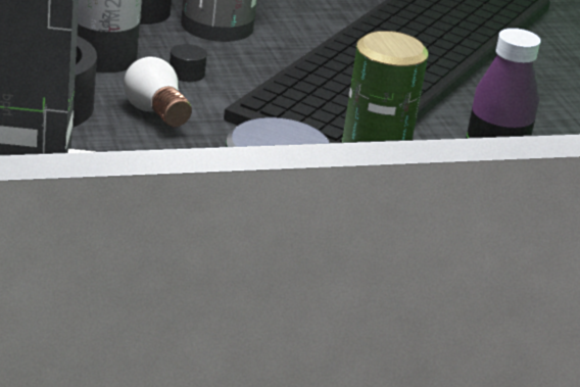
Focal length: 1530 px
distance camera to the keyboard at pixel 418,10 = 1503 mm
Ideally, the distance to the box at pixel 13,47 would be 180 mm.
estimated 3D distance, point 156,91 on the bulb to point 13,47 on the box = 159 mm
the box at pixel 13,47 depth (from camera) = 1129 mm
